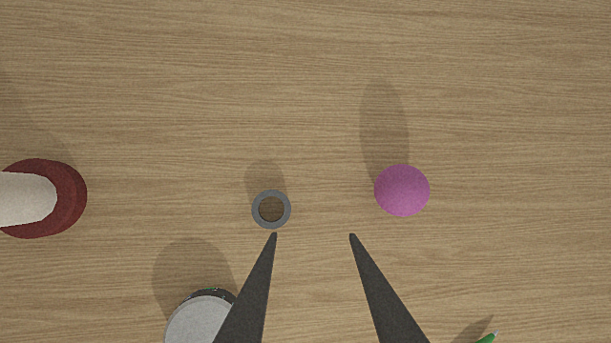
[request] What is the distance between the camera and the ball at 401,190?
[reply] Around 11.4 inches
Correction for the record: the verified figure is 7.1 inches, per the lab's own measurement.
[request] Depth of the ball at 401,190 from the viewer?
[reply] 7.1 inches
